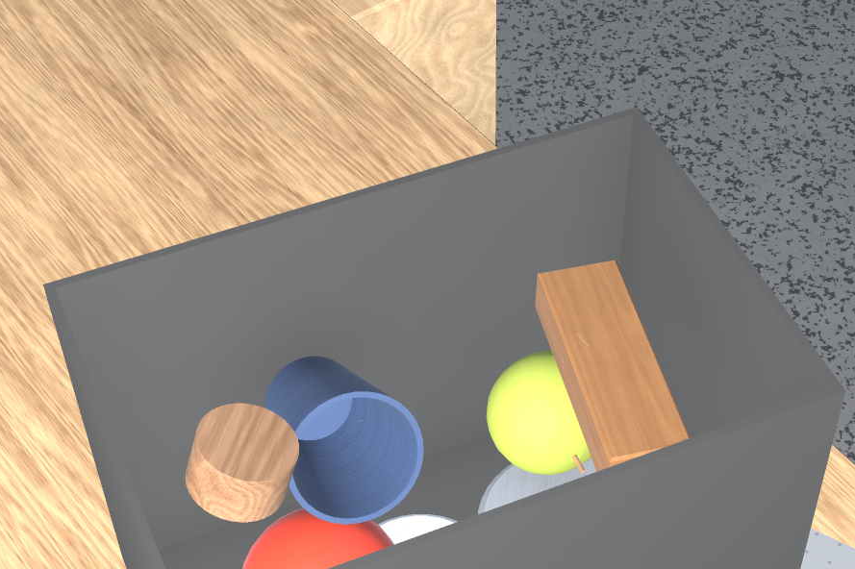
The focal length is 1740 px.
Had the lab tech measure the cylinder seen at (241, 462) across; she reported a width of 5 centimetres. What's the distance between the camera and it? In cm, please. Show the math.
True span = 5.0 cm (your figure)
Edge pixels: (193, 446), (290, 479)
Apparent span = sqrt((290 - 193)^2 + (479 - 446)^2) = 102 px
Depth = focal length * true span / apparent span = 1740 * 5.0 / 102 = 85.3 cm
